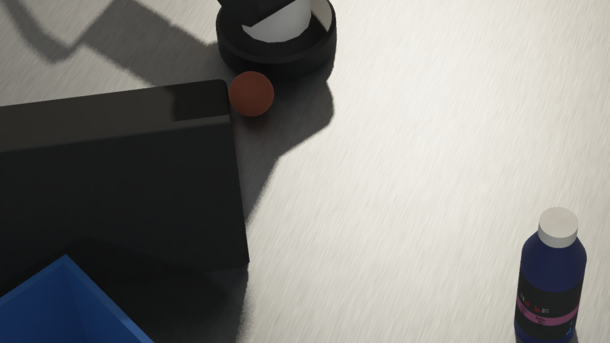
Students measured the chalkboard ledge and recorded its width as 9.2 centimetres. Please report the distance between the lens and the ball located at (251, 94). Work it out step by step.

True size ≈ 4.2 cm
Edges: (229, 93), (273, 93)
Apparent size = 273 - 229 = 44 px
Focal length ≈ 1390 px
Depth = focal length × true size / apparent size = 1390 × 4.2 / 44 = 132.7 cm
